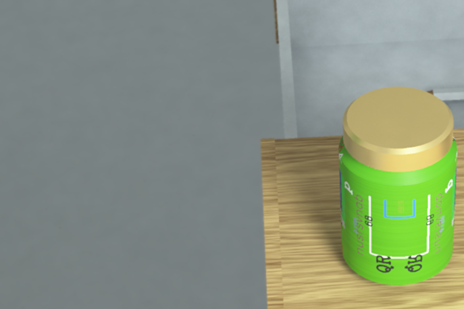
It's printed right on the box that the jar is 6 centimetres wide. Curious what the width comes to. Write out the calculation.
Physical size: about 6.0 cm (as stated)
So the width is 6.0 cm.
